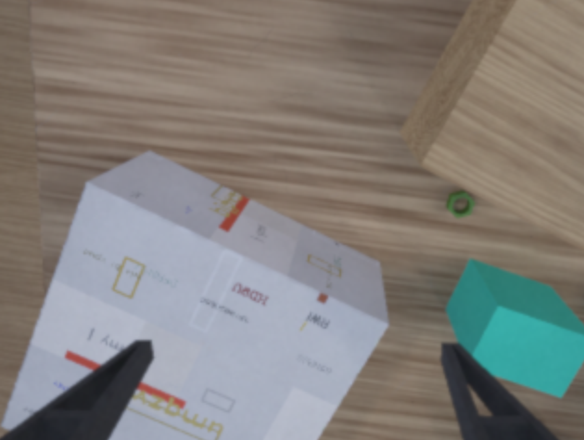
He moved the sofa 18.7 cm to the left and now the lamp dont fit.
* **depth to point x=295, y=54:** 18.6 cm.
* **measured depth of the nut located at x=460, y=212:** 19.5 cm.
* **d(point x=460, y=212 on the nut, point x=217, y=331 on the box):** 10.5 cm.
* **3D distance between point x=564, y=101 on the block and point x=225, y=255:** 10.8 cm.
